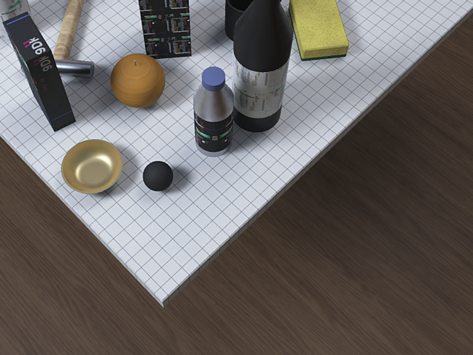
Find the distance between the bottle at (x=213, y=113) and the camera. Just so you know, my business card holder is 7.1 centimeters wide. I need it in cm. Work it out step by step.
Actual span ≈ 5.3 cm
Edge pixels: (193, 111), (233, 111)
Apparent span = 233 − 193 = 40 px
Focal length ≈ 640 px
Distance from the camera = focal length × actual span / apparent span = 640 × 5.3 / 40 = 84.8 cm
